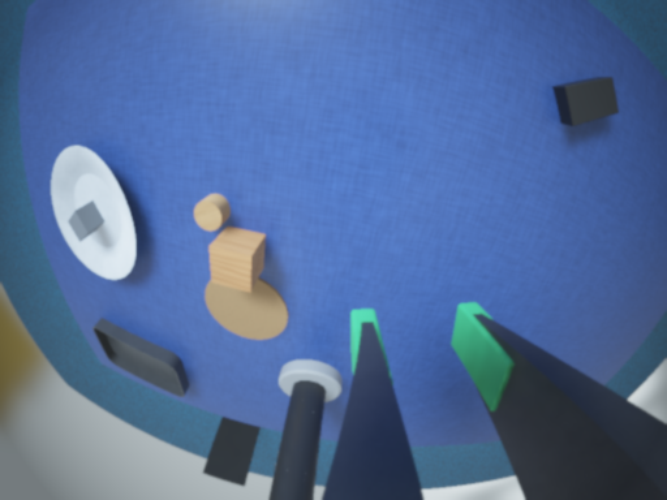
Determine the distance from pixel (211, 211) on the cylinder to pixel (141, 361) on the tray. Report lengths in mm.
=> 425
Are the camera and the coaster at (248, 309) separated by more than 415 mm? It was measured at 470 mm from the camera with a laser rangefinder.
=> Yes.
